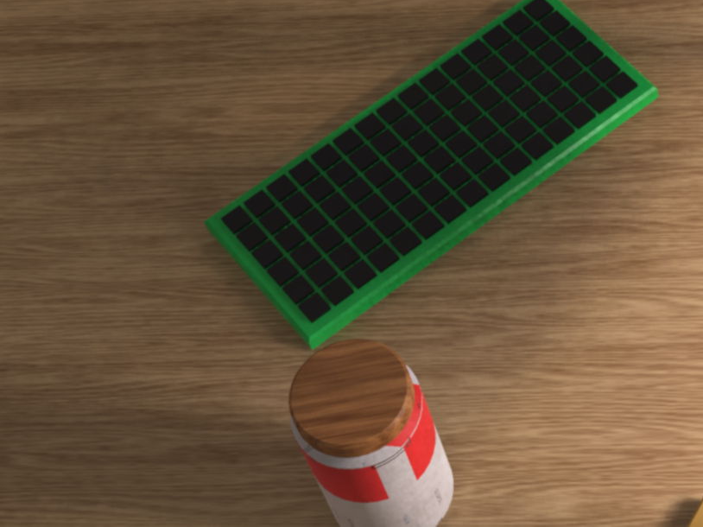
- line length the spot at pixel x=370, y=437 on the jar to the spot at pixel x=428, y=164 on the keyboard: 29.8 cm
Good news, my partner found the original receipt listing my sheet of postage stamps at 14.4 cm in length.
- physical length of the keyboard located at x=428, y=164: 30.1 cm
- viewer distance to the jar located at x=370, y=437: 117.2 cm
